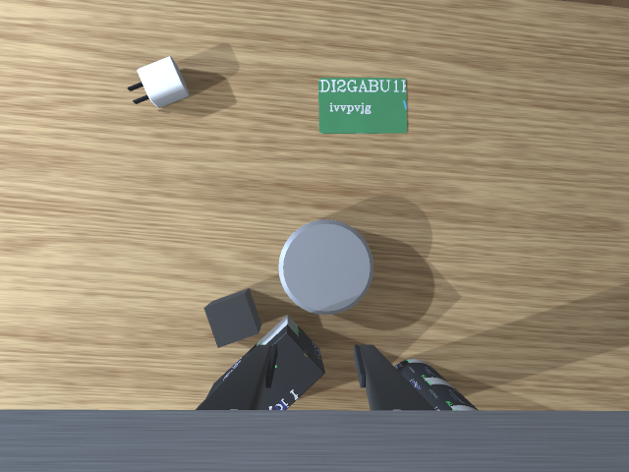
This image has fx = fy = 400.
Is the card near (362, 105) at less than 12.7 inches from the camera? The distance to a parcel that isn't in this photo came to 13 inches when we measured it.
no
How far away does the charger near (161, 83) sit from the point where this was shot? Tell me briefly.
The z-distance from the camera to the charger near (161, 83) is 14 inches.
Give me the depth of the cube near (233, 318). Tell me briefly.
The distance from the camera to the cube near (233, 318) is 13.7 inches.
